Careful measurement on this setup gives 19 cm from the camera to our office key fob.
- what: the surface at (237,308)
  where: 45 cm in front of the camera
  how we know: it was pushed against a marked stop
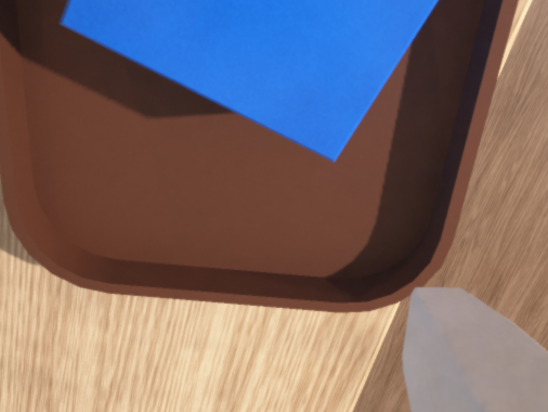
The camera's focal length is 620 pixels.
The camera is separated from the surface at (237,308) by 45 cm.
